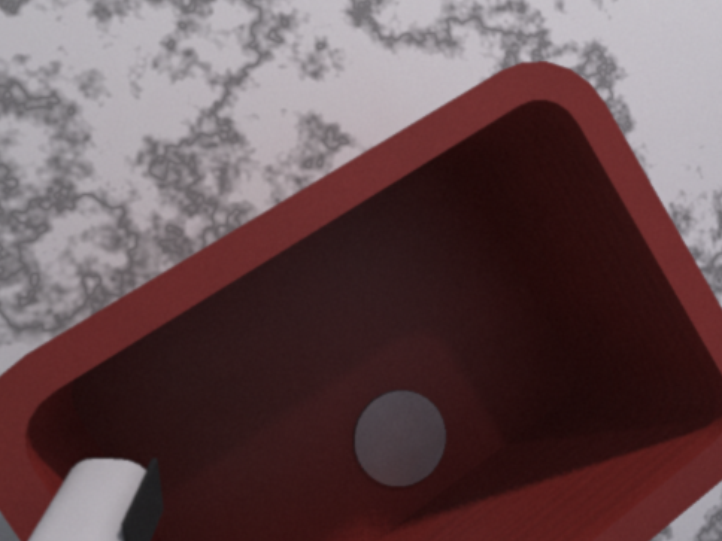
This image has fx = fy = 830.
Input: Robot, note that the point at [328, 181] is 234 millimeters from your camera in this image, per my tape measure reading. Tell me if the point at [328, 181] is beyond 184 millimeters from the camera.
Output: Yes.
